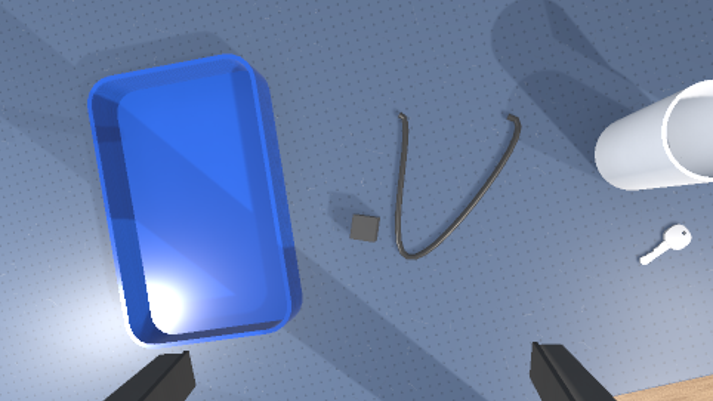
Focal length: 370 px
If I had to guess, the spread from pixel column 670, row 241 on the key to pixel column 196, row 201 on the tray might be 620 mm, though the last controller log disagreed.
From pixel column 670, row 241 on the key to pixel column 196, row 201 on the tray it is 502 mm.
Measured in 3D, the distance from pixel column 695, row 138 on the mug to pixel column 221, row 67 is 465 mm.
